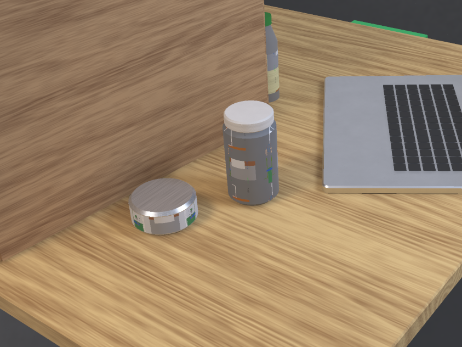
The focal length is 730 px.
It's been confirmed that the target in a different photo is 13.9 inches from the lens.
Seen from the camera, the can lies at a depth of 35.1 inches.
